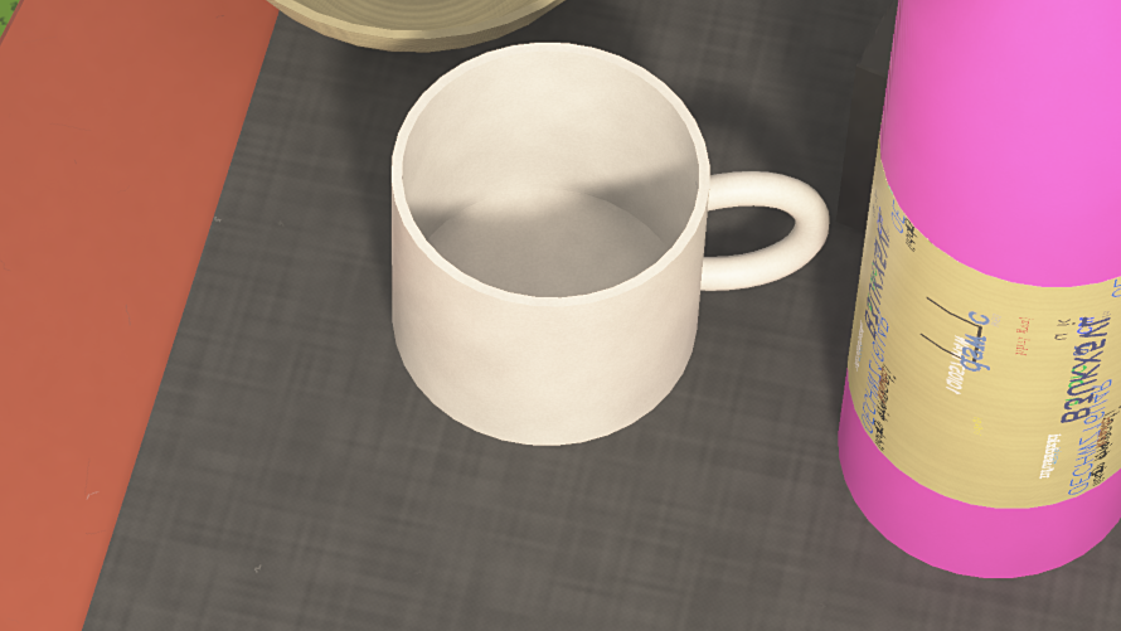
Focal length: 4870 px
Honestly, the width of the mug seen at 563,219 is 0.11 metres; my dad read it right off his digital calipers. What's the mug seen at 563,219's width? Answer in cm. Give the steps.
Real span ~ 11.0 cm, as given
So the width is 11.0 cm.
